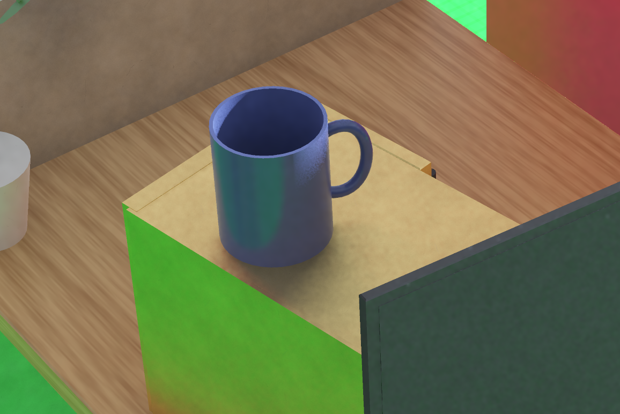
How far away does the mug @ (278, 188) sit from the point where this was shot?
1.65 m.
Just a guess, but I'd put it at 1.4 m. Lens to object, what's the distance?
1.65 m.
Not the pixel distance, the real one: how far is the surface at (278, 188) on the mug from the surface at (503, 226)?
0.2 m.
